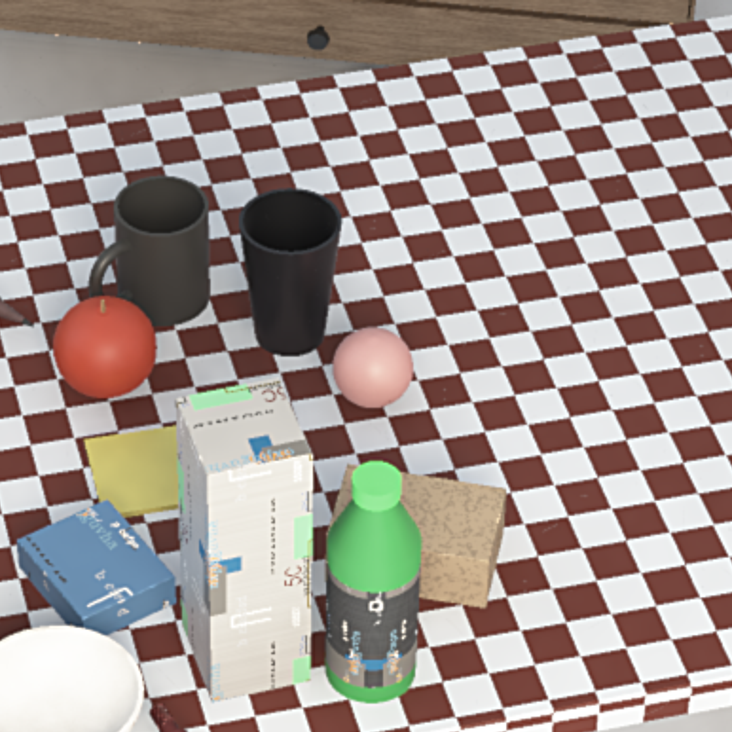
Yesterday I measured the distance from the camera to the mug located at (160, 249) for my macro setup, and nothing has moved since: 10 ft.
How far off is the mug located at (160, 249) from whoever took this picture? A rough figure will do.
10 ft.
